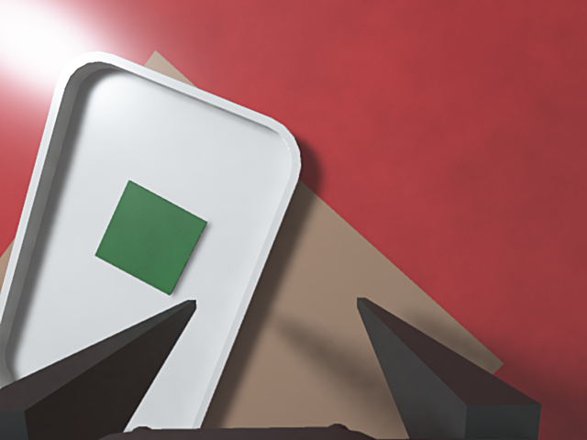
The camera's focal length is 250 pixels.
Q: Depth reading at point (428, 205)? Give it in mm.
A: 157 mm.
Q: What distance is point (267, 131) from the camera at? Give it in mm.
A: 153 mm.
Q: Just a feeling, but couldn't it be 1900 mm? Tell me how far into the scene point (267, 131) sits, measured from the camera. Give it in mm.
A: 153 mm.
